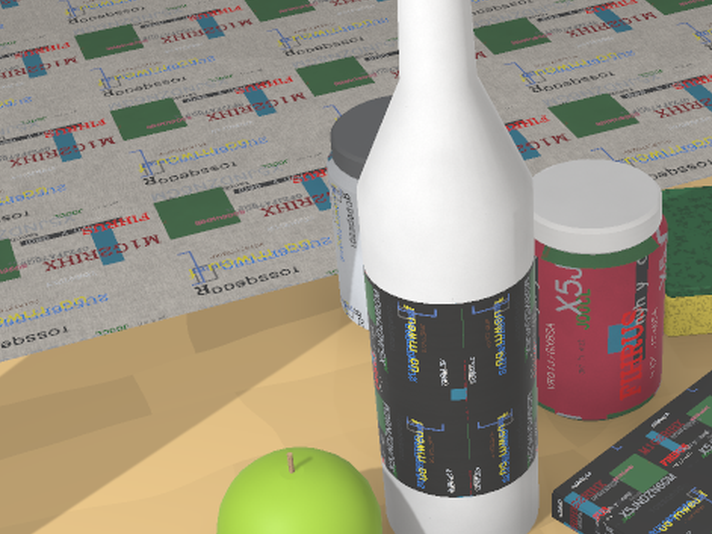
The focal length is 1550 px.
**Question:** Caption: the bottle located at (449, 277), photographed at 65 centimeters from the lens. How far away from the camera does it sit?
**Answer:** 65 centimeters from the camera.

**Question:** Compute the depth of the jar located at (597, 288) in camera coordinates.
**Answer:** The depth is 76.3 centimeters.

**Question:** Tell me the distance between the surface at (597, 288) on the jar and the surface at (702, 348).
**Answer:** Straight line: 12.9 centimeters.

